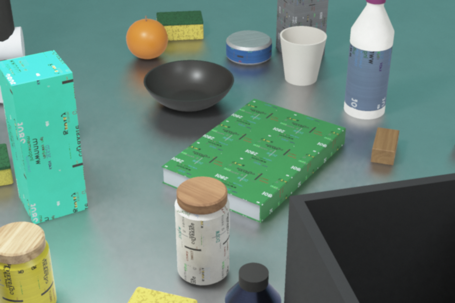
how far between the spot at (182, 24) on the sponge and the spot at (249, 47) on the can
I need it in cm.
The 3D distance between the spot at (182, 24) on the sponge and the spot at (249, 47) on the can comes to 16.5 cm.
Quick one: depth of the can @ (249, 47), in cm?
The camera sees the can @ (249, 47) at a depth of 143.9 cm.
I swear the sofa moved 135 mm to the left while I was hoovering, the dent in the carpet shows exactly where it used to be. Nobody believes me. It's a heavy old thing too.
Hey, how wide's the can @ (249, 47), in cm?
The span of the can @ (249, 47) from edge to edge is 8.3 cm.
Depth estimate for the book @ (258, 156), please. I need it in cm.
The book @ (258, 156) sits 114.5 cm from the camera.
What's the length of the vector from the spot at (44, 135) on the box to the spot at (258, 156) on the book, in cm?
The 3D distance between the spot at (44, 135) on the box and the spot at (258, 156) on the book comes to 31.2 cm.
